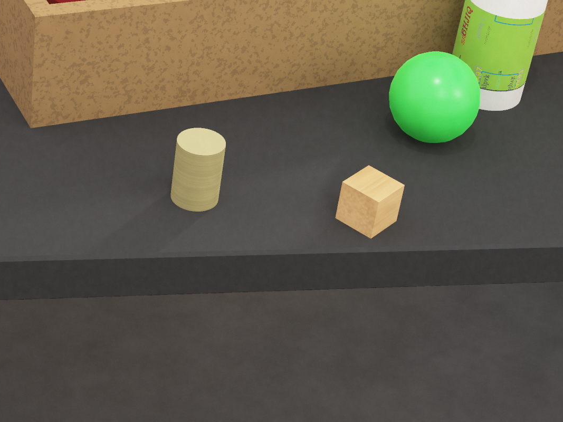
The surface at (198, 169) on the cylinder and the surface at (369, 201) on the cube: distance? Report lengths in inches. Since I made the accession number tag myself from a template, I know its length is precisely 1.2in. About 3.8in
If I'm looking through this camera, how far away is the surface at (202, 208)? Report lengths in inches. About 31.9in
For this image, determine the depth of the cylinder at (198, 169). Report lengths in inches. About 31.2in
